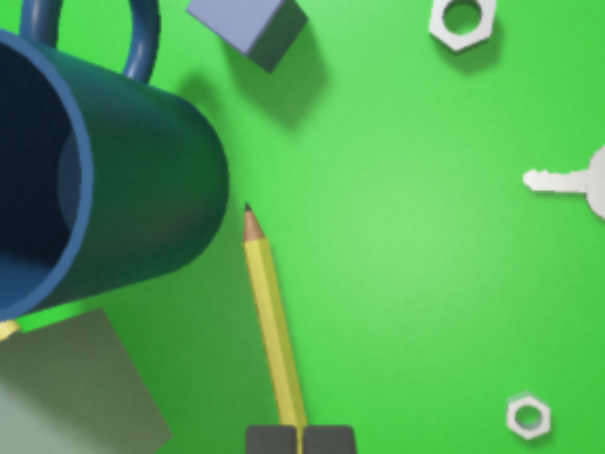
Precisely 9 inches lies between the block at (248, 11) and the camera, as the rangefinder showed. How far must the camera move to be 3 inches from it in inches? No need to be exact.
6

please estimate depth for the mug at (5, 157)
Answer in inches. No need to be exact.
10

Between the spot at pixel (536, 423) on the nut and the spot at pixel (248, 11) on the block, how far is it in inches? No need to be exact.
7

